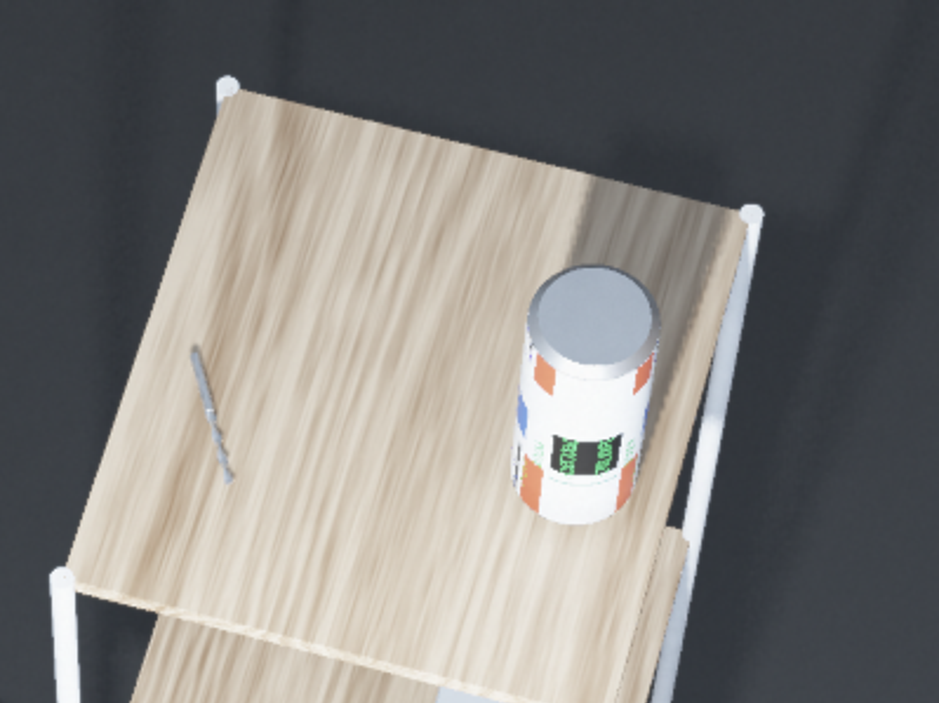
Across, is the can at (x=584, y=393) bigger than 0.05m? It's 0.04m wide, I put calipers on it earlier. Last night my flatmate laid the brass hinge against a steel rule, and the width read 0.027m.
no
